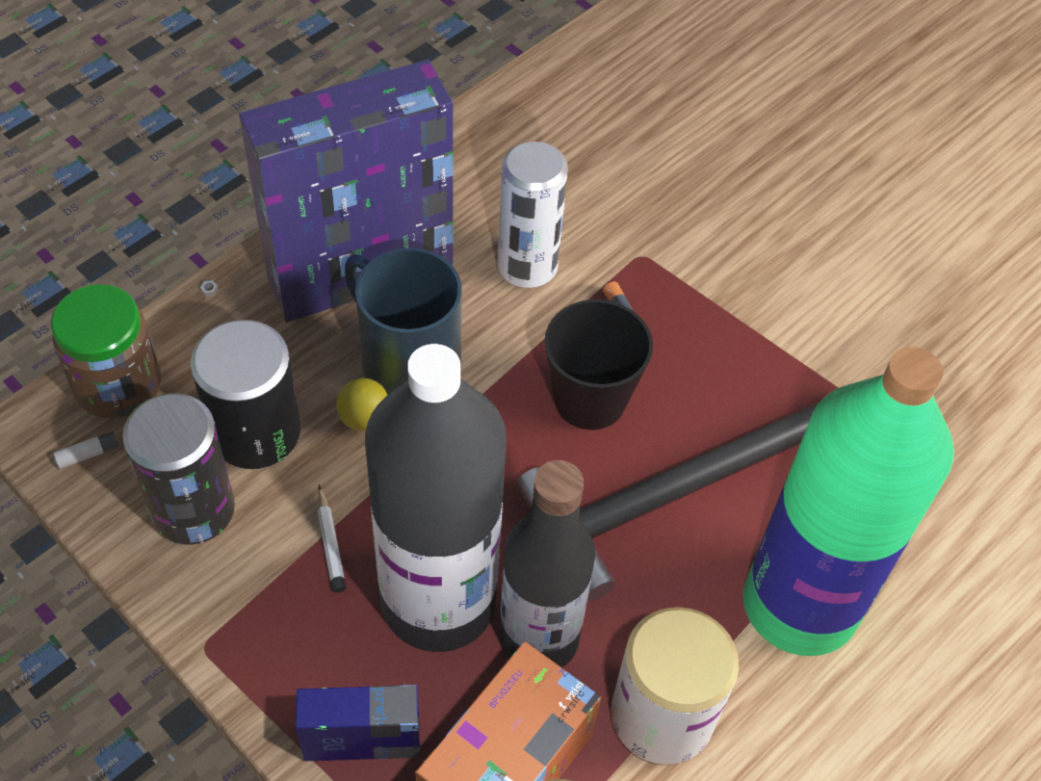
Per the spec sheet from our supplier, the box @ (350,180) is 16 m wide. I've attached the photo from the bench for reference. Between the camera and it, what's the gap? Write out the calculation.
16 m can't be right, so I'll go by the picture.
Real size ~ 16.1 cm
Opposite edges: (257, 218), (452, 163)
Size in pixels = sqrt((452 - 257)**2 + (218 - 163)**2) = 203 px
Focal length ~ 1410 px
Depth = focal length * real size / size in pixels = 1410 * 16.1 / 203 = 111.8 cm
